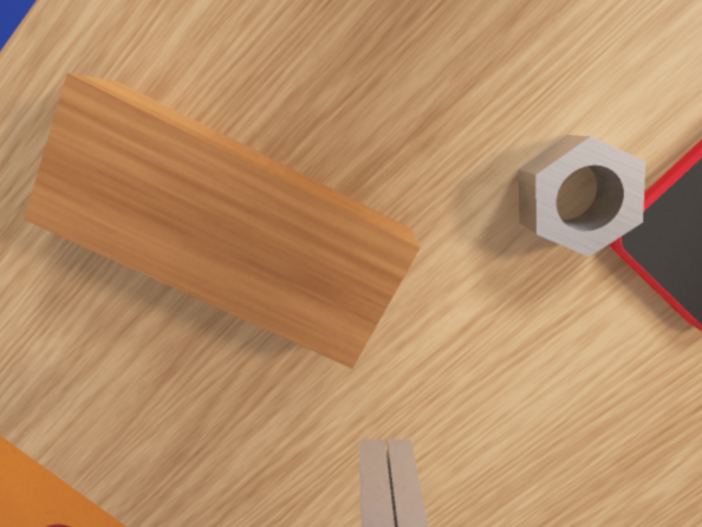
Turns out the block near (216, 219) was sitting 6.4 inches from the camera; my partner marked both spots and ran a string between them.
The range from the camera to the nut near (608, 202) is 7 inches.
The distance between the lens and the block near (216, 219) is 6.4 inches.
